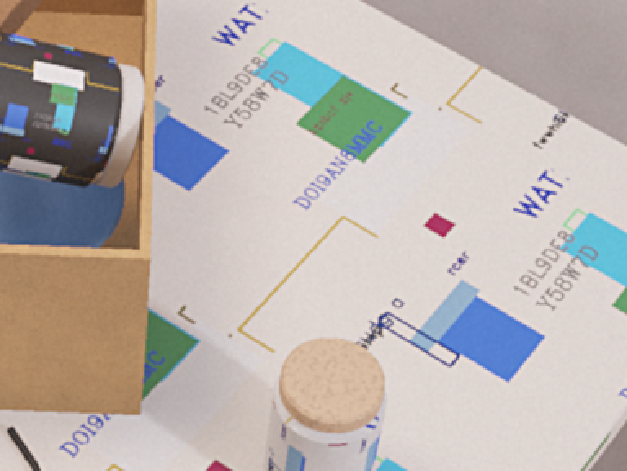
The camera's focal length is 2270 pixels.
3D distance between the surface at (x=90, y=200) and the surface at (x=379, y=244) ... 0.22 m.
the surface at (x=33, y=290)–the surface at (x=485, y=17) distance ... 0.6 m.
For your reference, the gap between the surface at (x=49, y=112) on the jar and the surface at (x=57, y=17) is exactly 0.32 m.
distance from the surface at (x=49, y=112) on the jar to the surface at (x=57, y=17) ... 0.32 m.
